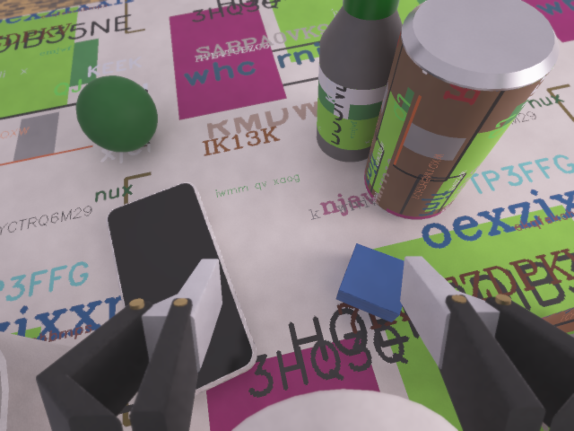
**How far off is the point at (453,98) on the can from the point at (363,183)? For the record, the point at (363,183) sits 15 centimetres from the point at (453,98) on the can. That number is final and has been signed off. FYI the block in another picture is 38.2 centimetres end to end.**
15 centimetres.

